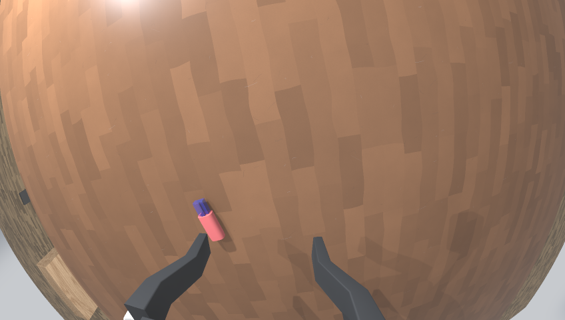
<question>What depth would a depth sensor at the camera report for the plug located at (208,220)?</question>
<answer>Estimated at 21.2 centimetres.</answer>
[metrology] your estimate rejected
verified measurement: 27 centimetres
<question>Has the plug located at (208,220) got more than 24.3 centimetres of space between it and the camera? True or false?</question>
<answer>true</answer>
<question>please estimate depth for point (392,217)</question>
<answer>It's 28.6 centimetres away.</answer>
